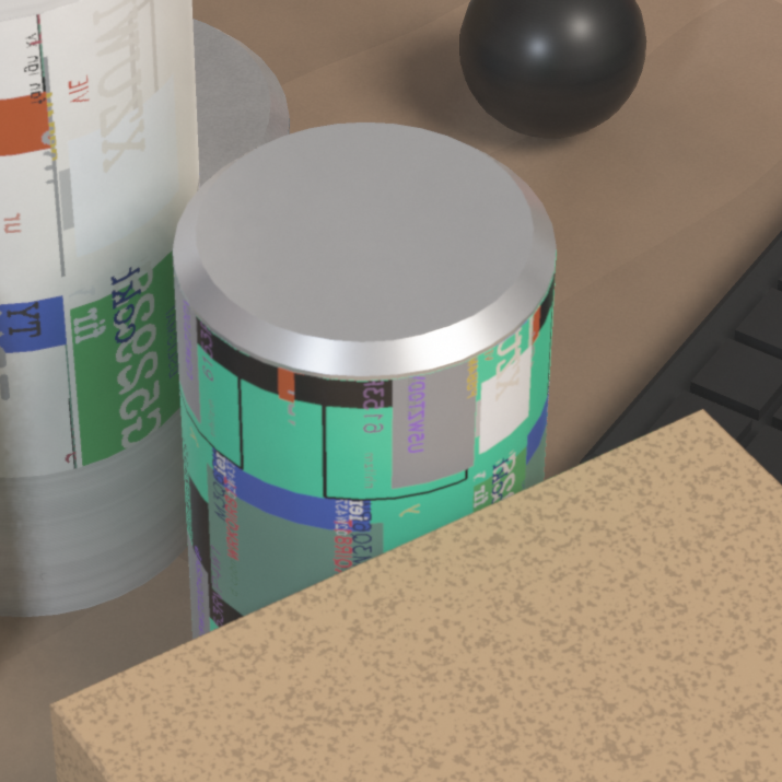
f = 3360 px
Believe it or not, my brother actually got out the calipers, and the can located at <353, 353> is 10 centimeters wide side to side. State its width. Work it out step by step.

True span = 10.0 cm (as stated)
Answer: 10.0 cm
